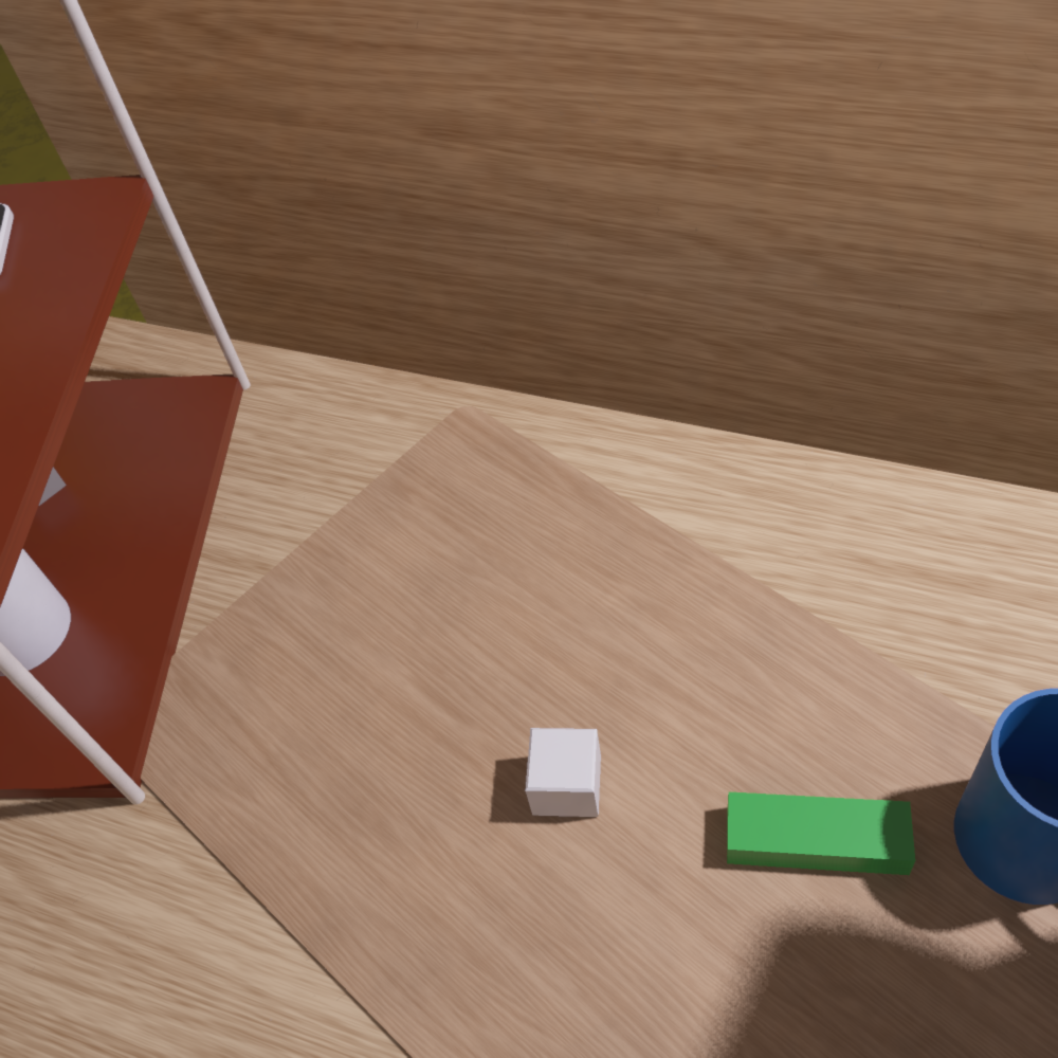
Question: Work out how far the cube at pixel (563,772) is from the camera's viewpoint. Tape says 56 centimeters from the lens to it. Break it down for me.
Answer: Distance from the camera = 56.0 cm (from the question)
No estimate is needed, so the answer is 56.0 cm.
